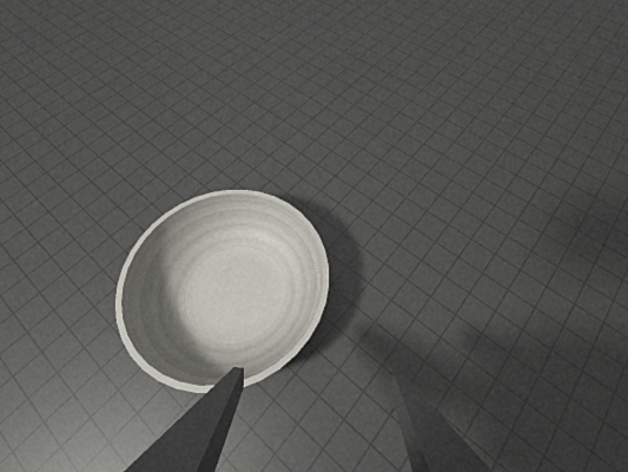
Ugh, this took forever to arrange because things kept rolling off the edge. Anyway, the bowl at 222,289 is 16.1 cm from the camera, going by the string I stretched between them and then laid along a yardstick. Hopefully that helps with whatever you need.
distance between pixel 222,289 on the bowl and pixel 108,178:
10.4 cm
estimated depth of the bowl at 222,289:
16.1 cm
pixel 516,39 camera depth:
24.8 cm
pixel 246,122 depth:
21.6 cm
